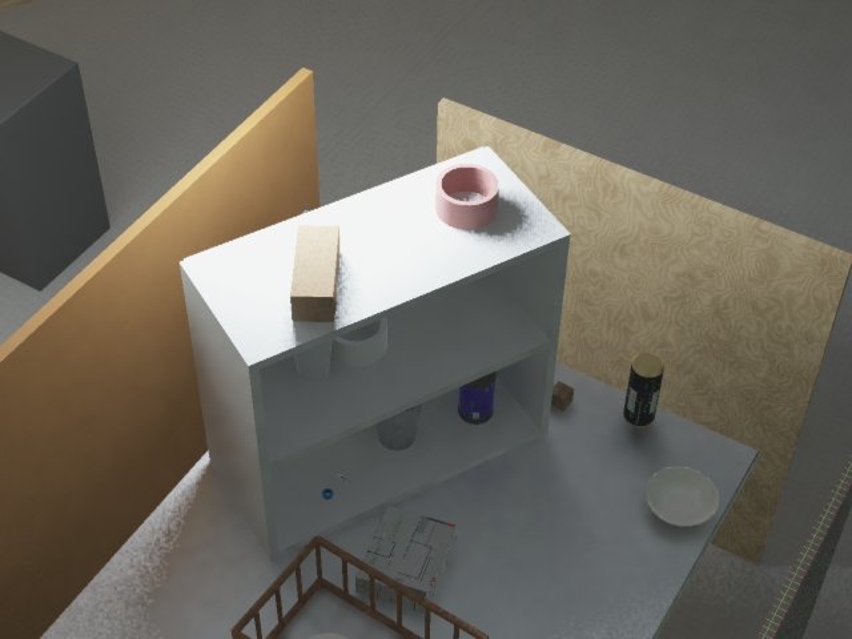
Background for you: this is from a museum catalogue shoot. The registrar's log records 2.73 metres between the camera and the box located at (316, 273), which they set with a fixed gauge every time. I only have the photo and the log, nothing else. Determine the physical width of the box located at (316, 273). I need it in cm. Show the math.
Depth = 273.0 cm (your figure)
Edges: (293, 271), (337, 275)
Size in pixels = sqrt((337 - 293)**2 + (275 - 271)**2) = 44 px
Focal length ~ 1480 px
Physical size = depth * size in pixels / focal length = 273.0 * 44 / 1480 = 8.1 cm
